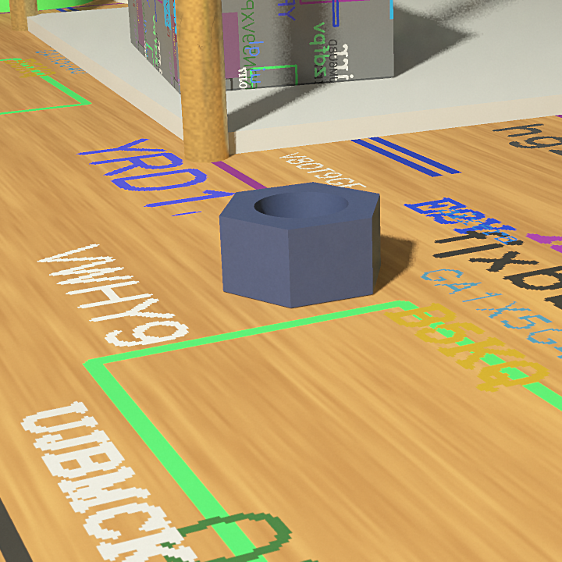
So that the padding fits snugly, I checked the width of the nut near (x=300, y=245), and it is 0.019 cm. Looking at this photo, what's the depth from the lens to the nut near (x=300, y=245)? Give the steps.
0.019 cm can't be right, so I'll go by the picture.
Physical size ≈ 3.3 cm
Opposite edges: (221, 246), (380, 243)
Size in pixels = √((380 - 221)² + (246 - 243)²) = 159 px
Focal length ≈ 1340 px
Depth = focal length · physical size / size in pixels = 1340 · 3.3 / 159 = 27.8 cm
